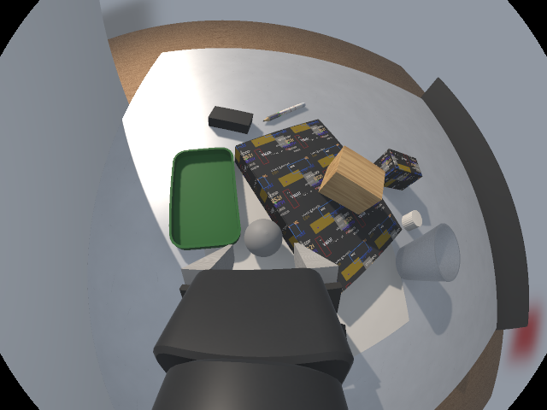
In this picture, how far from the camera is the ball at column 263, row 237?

Approx. 192mm

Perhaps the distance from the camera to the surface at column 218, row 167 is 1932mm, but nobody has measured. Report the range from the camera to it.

Approx. 256mm

